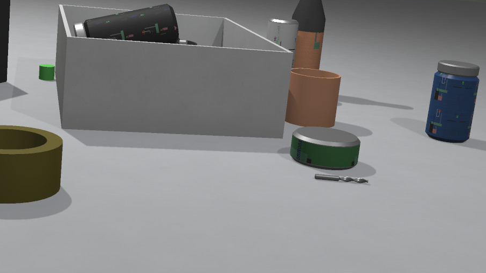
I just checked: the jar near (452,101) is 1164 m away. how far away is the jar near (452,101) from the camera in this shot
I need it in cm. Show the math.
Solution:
1164 m can't be right, so I'll go by the picture.
Real span ≈ 11.9 cm
Opposite edges: (446, 142), (459, 61)
Span in the image = √((459 − 446)² + (142 − 61)²) = 82 px
Focal length ≈ 790 px
Depth = focal length × real span / span in the image = 790 × 11.9 / 82 = 114.6 cm
